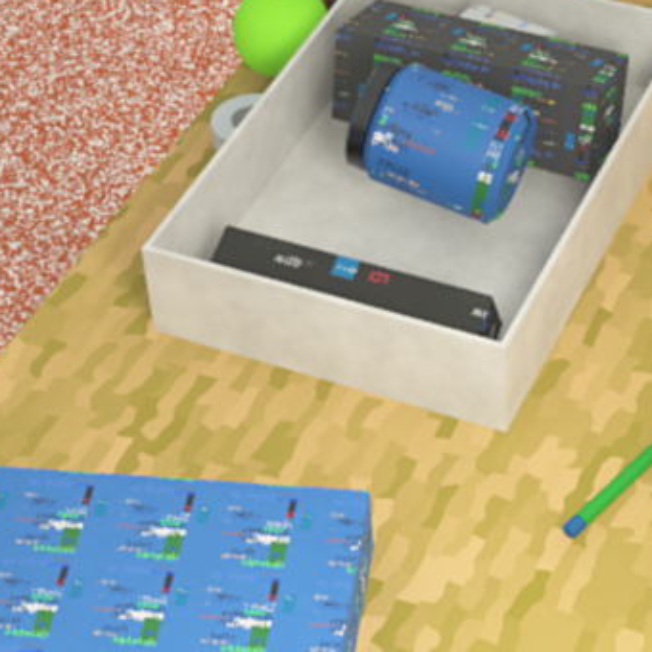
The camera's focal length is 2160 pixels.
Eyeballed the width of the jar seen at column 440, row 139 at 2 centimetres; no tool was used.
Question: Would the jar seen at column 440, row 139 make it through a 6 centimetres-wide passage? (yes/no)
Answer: No.

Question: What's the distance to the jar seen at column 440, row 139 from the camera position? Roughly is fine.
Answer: Roughly 146 centimetres from the viewpoint.

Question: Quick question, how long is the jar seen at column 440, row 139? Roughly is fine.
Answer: About 12 centimetres.

